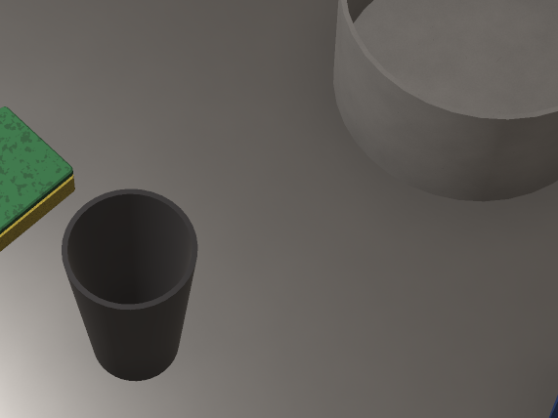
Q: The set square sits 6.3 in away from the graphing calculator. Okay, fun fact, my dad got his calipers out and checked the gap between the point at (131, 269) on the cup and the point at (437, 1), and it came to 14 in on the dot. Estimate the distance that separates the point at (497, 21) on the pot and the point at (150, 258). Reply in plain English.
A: From the point at (497, 21) on the pot to the point at (150, 258) it is 14.5 in.
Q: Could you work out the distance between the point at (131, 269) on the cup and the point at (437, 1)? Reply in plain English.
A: The vector from the point at (131, 269) on the cup to the point at (437, 1) has a length of 14 in.
